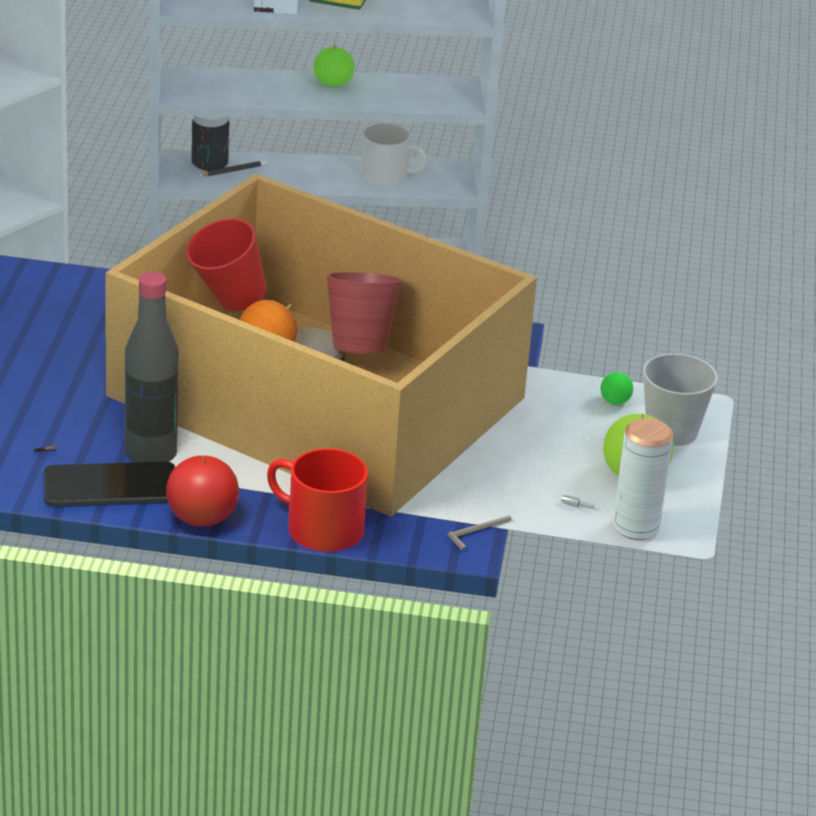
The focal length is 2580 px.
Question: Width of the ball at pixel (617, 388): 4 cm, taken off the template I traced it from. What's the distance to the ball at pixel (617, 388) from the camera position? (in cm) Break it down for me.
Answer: Physical size ≈ 4.0 cm (as stated)
Edges: (600, 388), (632, 388)
Size in pixels = 632 - 600 = 32 px
Distance from the camera = focal length × physical size / size in pixels = 2580 × 4.0 / 32 = 322.5 cm
